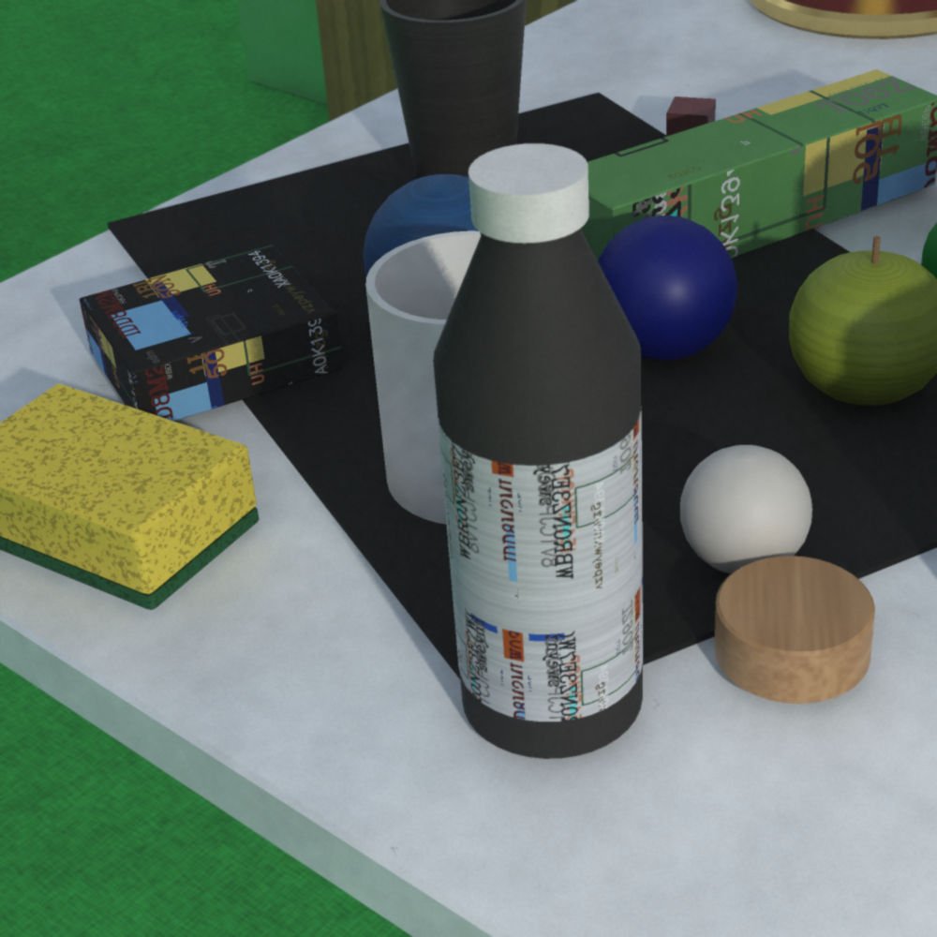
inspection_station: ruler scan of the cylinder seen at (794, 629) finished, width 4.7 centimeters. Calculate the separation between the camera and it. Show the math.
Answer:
Real size ≈ 4.7 cm (your figure)
Endpoints: (715, 626), (872, 633)
Size in pixels = √((872 − 715)² + (633 − 626)²) = 157 px
Focal length ≈ 1740 px
Depth = focal length × real size / size in pixels = 1740 × 4.7 / 157 = 52.1 cm
